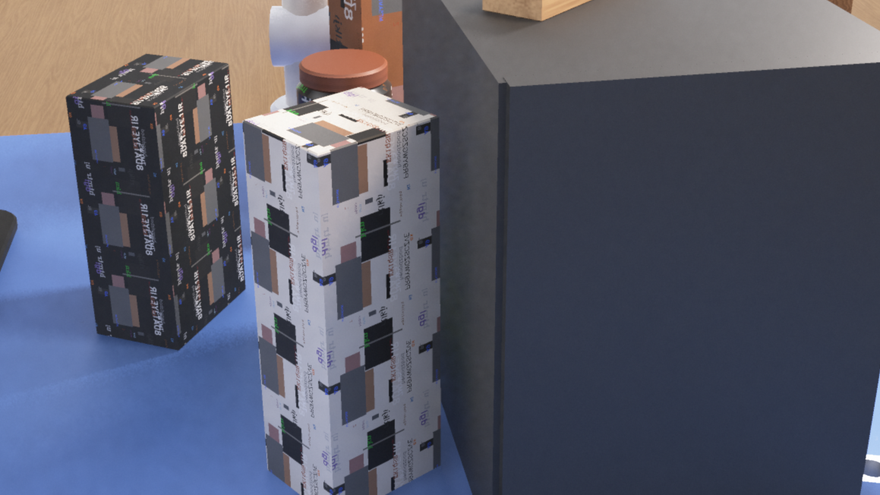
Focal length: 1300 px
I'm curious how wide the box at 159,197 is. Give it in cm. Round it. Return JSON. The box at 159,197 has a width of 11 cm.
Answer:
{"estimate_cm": 11}
